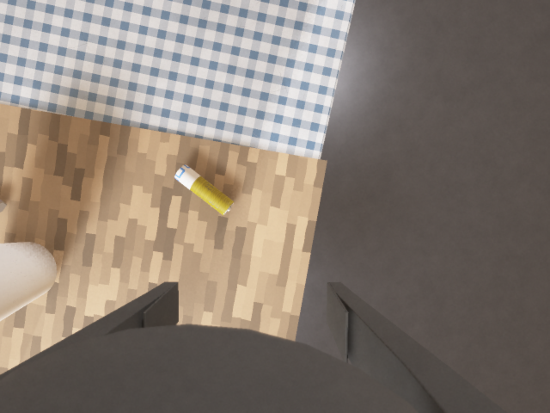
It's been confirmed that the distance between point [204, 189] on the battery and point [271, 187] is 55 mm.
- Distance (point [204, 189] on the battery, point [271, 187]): 55 mm
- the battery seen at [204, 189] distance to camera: 235 mm
